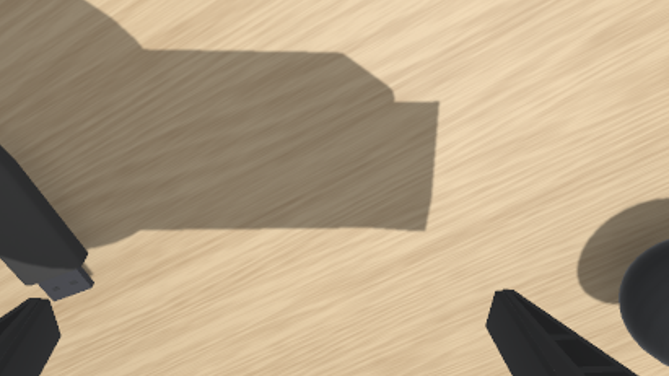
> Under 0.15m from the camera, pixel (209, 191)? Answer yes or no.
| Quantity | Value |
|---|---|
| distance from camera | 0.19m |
no
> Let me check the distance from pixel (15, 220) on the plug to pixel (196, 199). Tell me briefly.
I get 0.07m.
